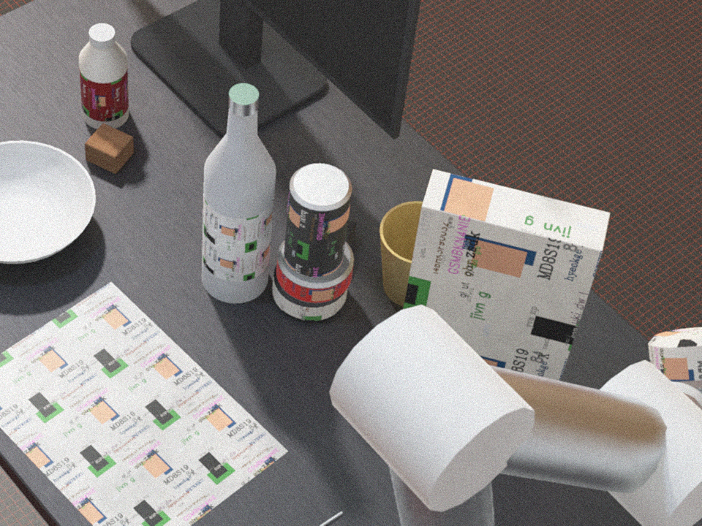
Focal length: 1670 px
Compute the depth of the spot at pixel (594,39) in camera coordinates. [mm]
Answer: about 3168 mm
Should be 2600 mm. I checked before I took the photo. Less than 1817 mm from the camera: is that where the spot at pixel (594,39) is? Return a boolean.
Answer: false
